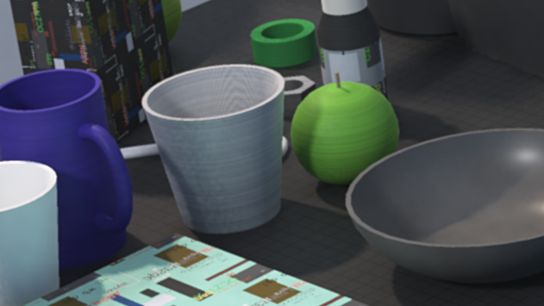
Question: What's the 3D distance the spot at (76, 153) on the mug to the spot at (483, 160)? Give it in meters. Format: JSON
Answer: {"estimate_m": 0.25}

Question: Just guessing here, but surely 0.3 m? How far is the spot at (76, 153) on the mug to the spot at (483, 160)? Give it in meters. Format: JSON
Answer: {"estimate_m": 0.25}

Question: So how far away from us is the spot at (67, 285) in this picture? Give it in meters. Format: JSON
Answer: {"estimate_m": 1.55}

